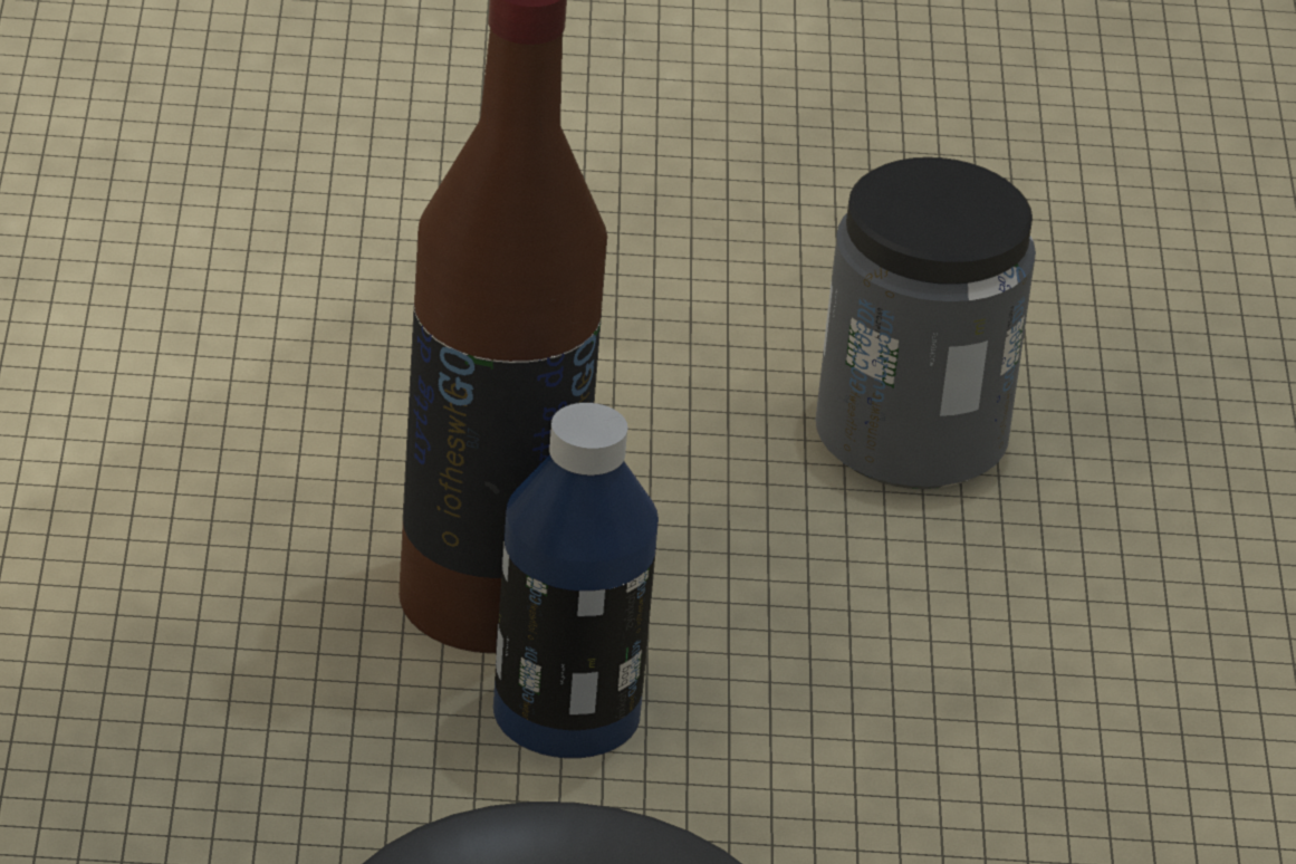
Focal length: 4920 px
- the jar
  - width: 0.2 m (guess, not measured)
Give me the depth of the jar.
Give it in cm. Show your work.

Physical size: about 8.5 cm
Endpoints: (828, 309), (1022, 336)
Size in pixels = sqrt((1022 - 828)^2 + (336 - 309)^2) = 196 px
Depth = focal length * physical size / size in pixels = 4920 * 8.5 / 196 = 213.4 cm
